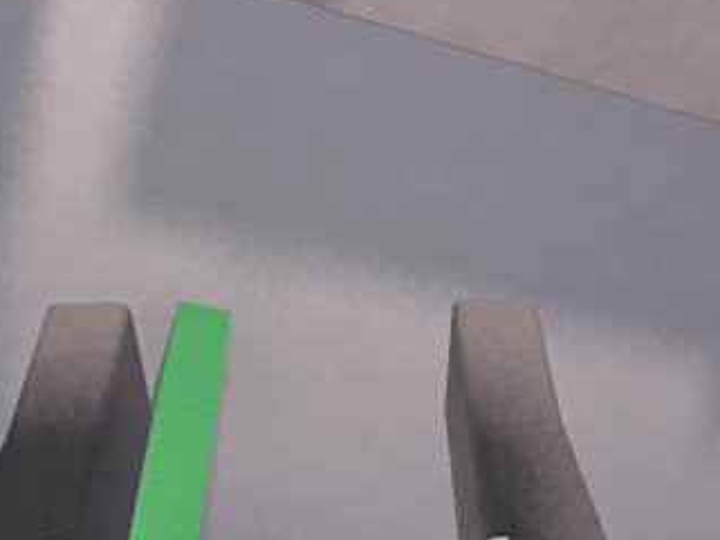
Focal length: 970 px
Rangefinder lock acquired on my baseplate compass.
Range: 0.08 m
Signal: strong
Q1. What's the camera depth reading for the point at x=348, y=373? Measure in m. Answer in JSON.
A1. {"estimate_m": 2.11}

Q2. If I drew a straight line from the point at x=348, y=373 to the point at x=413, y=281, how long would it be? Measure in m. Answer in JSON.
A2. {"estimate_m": 0.3}

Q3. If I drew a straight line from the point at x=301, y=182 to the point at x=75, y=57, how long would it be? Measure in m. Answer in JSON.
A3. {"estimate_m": 0.45}

